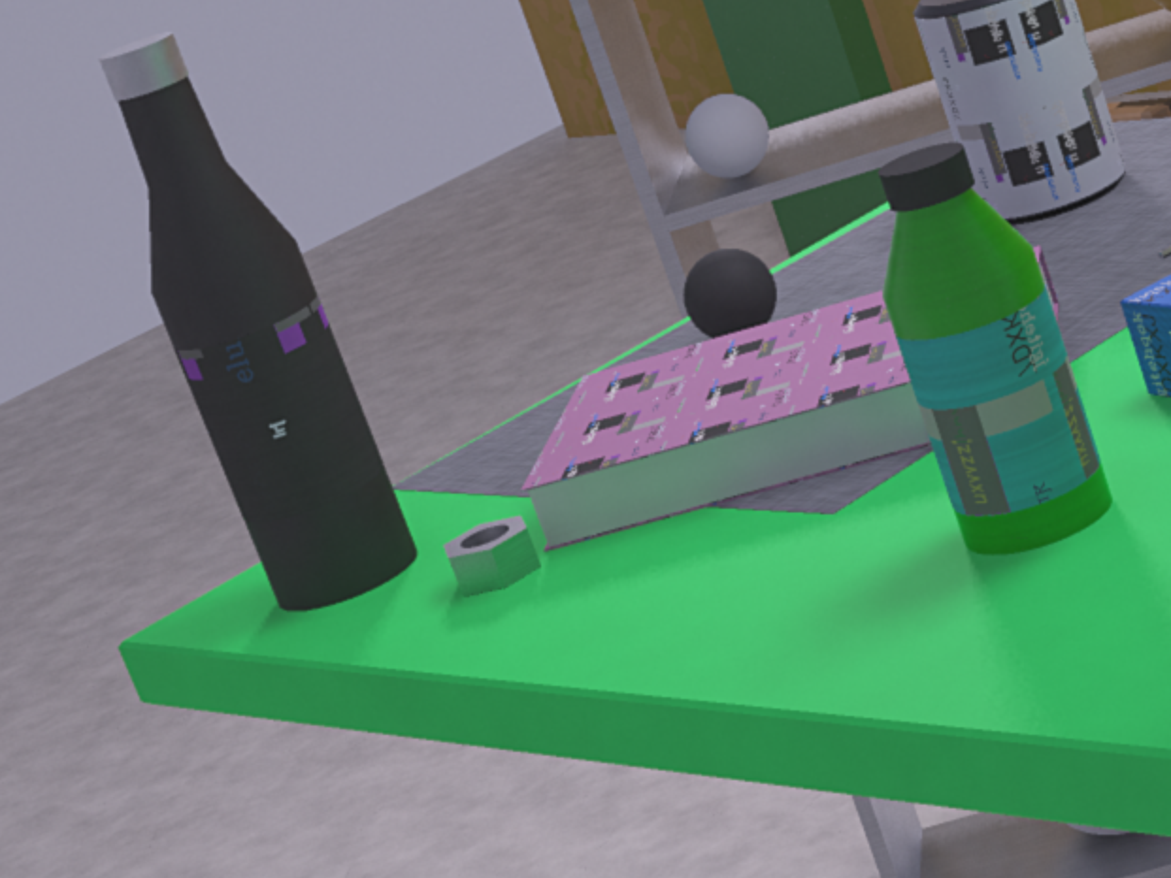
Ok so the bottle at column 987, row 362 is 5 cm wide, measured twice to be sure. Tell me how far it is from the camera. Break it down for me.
Physical size ≈ 5.0 cm (as stated)
Opposite edges: (908, 371), (1057, 323)
Size in pixels = √((1057 − 908)² + (371 − 323)²) = 157 px
Focal length ≈ 3090 px
Distance = focal length × physical size / size in pixels = 3090 × 5.0 / 157 = 98.4 cm
